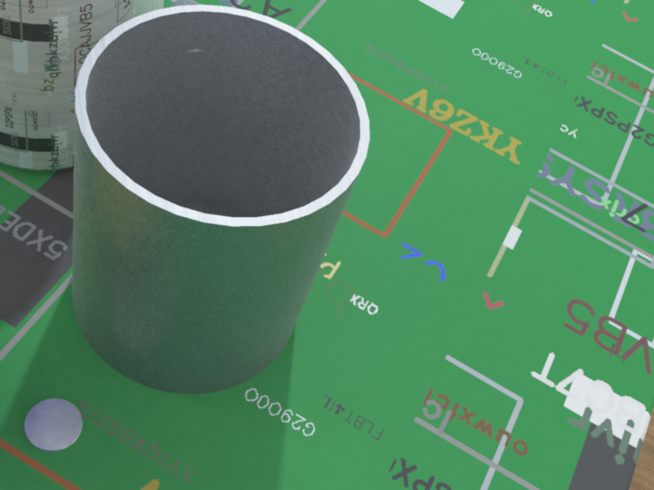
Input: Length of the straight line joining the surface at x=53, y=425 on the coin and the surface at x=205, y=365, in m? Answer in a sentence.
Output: The segment joining the surface at x=53, y=425 on the coin and the surface at x=205, y=365 has a length of 0.058 m.
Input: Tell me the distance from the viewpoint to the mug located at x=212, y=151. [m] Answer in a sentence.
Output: In camera coordinates, the mug located at x=212, y=151 has a depth of 0.359 m.
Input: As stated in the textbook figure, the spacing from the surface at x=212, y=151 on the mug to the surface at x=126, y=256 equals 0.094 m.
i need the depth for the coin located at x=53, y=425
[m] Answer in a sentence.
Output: The z-distance from the camera to the coin located at x=53, y=425 is 0.32 m.
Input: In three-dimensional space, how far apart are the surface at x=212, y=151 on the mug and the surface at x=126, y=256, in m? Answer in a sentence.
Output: Between the surface at x=212, y=151 on the mug and the surface at x=126, y=256, the distance is 0.094 m.
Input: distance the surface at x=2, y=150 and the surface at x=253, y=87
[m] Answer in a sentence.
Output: The Euclidean distance from the surface at x=2, y=150 to the surface at x=253, y=87 measures 0.116 m.
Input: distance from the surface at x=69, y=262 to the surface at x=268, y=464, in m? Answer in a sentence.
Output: The vector from the surface at x=69, y=262 to the surface at x=268, y=464 has a length of 0.115 m.
